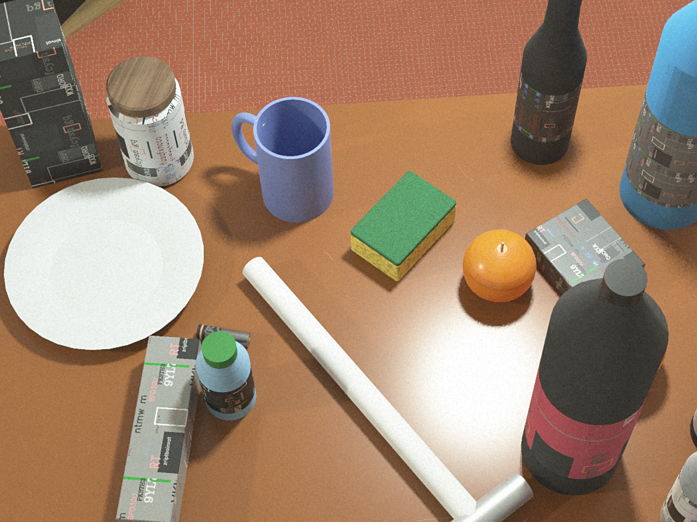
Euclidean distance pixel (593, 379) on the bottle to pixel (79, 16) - 77.1 inches
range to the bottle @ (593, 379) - 37.7 inches
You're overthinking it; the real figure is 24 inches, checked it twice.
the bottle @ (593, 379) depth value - 24 inches
